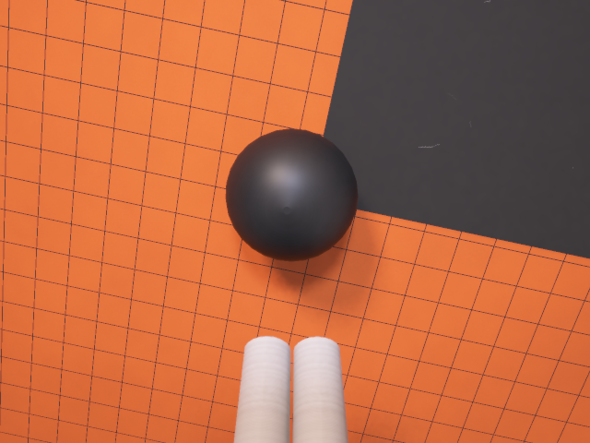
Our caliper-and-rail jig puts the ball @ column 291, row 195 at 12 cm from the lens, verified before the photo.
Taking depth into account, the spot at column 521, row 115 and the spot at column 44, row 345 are 22.4 cm apart.
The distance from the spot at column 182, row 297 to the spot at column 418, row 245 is 10.3 cm.
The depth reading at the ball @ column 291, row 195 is 12 cm.
